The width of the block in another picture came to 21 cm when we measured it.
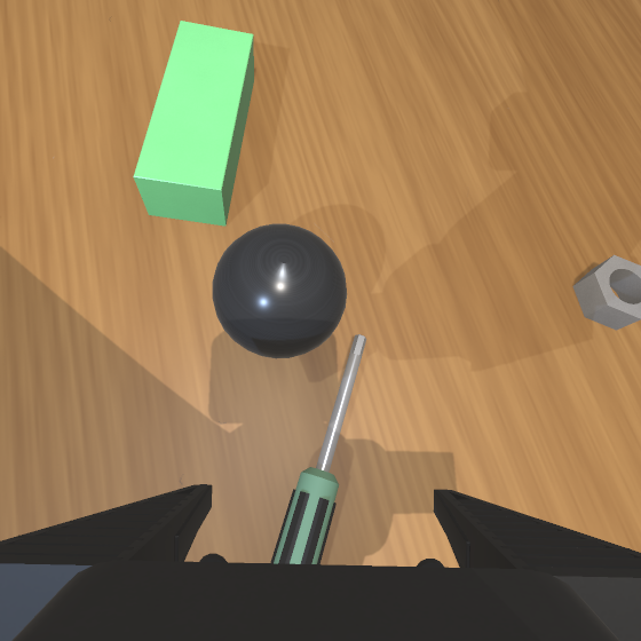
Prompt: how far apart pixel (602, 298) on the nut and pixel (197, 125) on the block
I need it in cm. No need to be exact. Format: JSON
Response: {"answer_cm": 22}

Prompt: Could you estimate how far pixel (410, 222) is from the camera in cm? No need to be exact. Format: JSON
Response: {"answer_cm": 24}

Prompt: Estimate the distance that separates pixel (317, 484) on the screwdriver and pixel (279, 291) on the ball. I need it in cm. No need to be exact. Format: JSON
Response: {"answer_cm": 8}

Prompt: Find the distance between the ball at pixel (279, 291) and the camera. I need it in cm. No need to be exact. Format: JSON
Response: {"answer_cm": 16}

